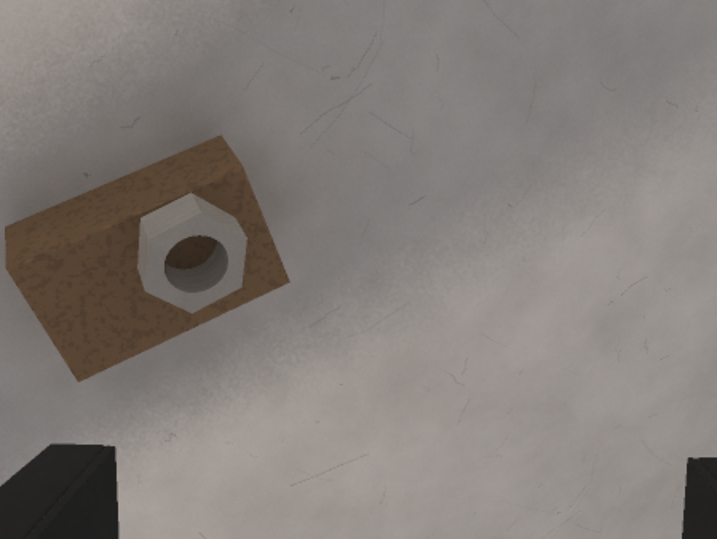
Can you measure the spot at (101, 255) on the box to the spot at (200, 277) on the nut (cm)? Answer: 3.3 centimeters
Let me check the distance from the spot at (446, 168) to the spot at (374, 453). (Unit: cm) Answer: 15.1 centimeters
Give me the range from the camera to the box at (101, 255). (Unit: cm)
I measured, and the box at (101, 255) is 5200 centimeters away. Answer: It looks closer to 27.7 centimeters, so I'd double-check that 5200 centimeters.
